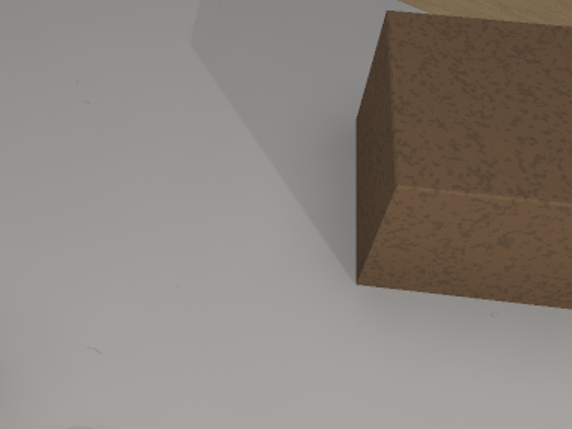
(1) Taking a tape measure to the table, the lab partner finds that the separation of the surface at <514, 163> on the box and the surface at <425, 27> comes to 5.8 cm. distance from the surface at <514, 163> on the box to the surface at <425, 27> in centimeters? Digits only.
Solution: 5.8
